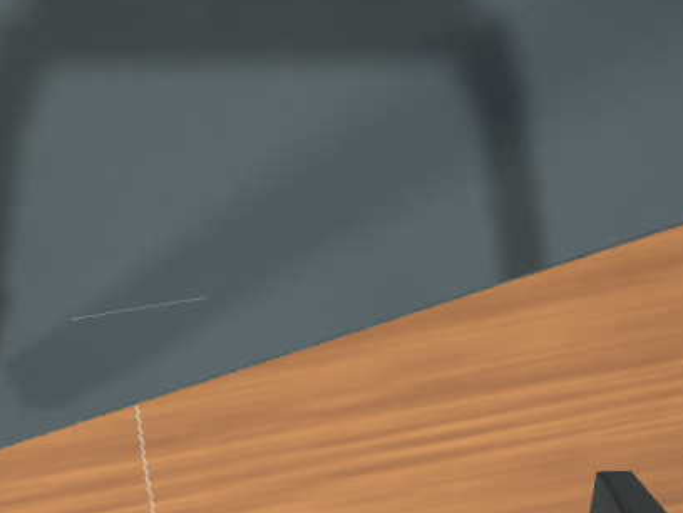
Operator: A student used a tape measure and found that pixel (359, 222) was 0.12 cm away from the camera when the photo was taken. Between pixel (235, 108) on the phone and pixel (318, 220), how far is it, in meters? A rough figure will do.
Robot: approx. 0.02m
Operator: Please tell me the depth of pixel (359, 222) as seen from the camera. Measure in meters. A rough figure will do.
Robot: 0.12 cm can't be right. It looks like about 0.12m.
